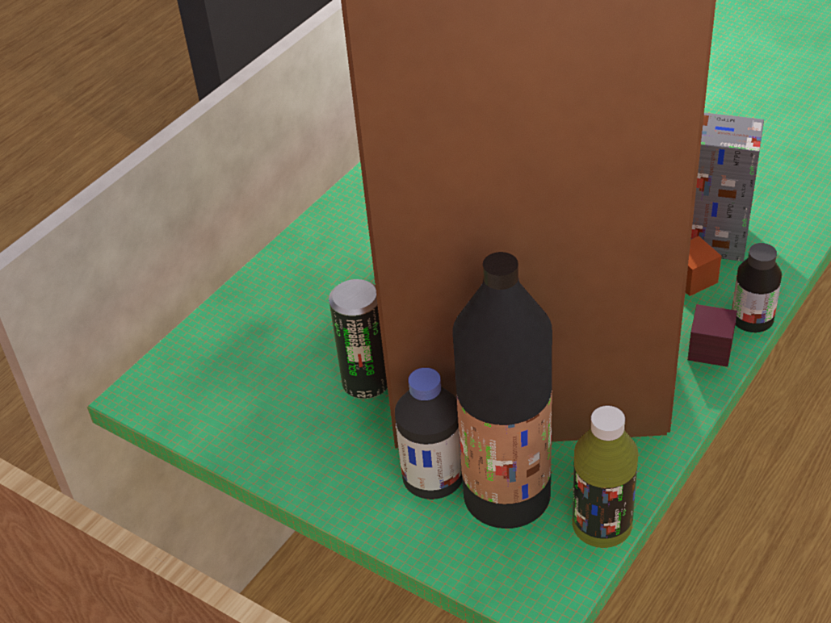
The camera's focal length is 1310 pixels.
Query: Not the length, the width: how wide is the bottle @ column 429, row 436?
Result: Close to 6 cm.
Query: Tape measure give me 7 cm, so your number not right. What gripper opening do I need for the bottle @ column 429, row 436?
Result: 7 cm
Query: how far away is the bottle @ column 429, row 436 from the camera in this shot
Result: 150 cm.
